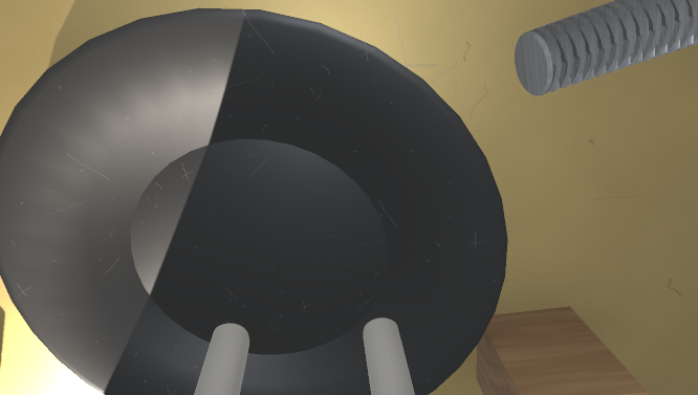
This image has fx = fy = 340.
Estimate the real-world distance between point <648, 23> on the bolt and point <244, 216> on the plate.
0.144 m

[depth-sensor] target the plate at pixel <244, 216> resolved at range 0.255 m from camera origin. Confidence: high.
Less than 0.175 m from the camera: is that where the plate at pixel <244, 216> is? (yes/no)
no

